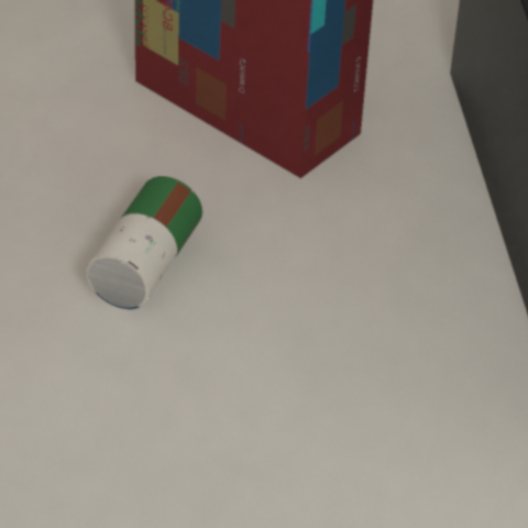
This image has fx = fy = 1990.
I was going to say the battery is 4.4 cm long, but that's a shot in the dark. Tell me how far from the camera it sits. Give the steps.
Physical size ≈ 5.5 cm
Endpoints: (105, 301), (183, 184)
Apparent size = √((183 − 105)² + (301 − 184)²) = 141 px
Distance from the camera = focal length × physical size ÷ apparent size = 1990 × 5.5 ÷ 141 = 77.6 cm
